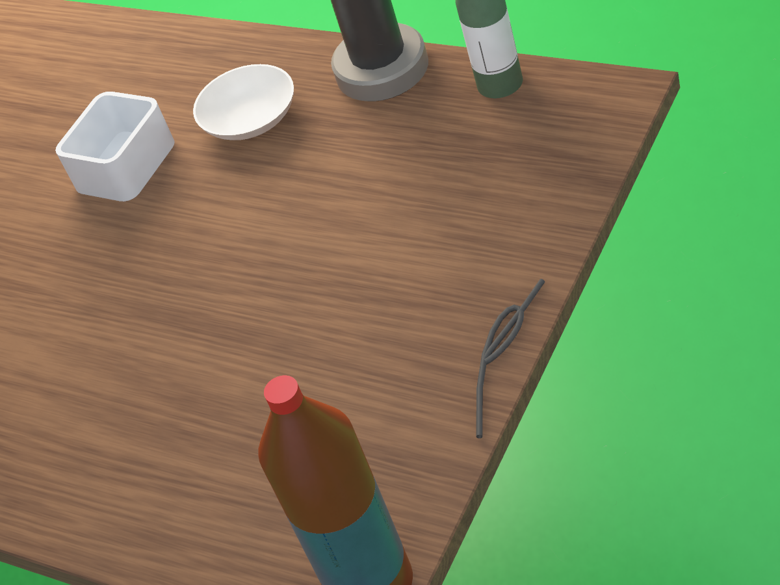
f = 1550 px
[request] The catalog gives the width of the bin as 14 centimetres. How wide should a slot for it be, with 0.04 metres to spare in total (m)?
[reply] Going by the figure you gave, it's 0.18 metres.
